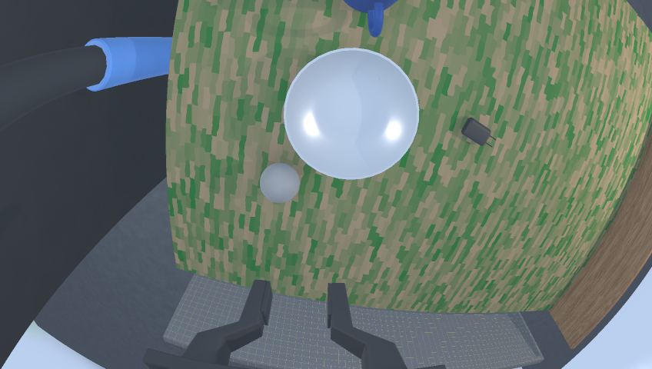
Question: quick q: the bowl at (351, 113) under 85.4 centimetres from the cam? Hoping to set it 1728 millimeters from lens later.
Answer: yes

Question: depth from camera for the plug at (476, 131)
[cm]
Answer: 36.2

